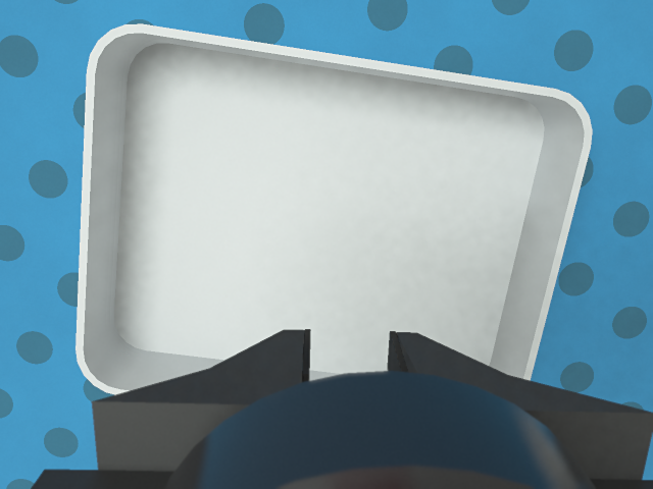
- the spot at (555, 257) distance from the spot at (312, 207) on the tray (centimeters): 12.8
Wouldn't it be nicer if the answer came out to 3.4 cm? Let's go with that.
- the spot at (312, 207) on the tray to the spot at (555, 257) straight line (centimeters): 12.8
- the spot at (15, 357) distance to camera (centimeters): 33.2
